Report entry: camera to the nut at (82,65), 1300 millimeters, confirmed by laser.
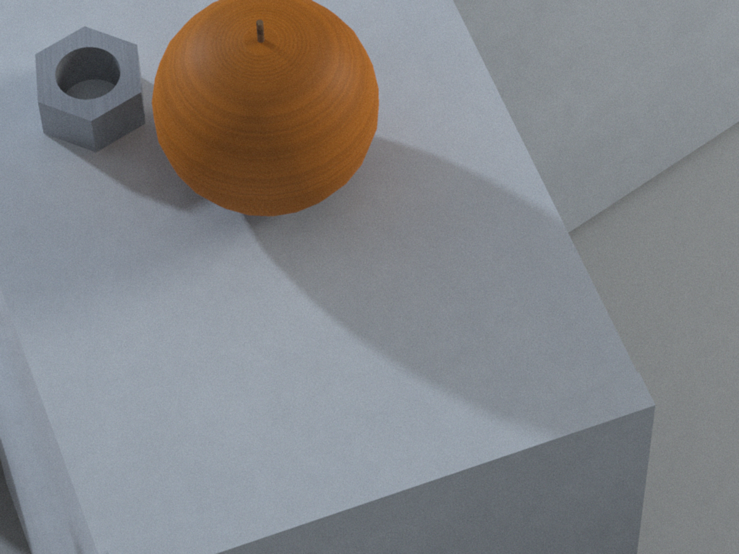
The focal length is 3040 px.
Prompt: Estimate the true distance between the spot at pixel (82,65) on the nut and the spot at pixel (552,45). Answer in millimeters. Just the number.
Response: 422

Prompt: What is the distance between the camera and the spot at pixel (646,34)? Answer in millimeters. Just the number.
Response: 1718

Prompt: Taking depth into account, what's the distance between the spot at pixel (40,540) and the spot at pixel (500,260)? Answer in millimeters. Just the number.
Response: 423

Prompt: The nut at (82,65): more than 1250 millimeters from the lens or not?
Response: yes

